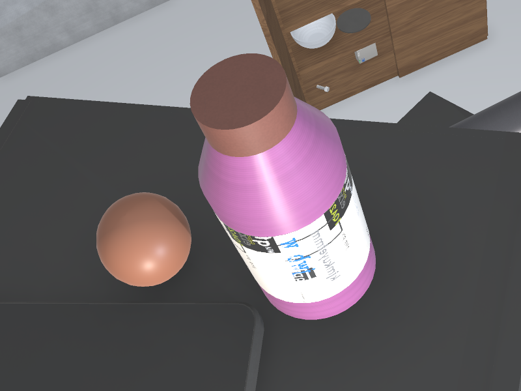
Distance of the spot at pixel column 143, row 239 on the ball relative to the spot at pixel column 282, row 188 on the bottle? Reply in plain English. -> That's roughly 0.086 m.
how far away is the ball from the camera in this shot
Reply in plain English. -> It's about 0.282 m away.
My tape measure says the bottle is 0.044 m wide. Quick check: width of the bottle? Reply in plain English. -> I'll go with the given 0.044 m.
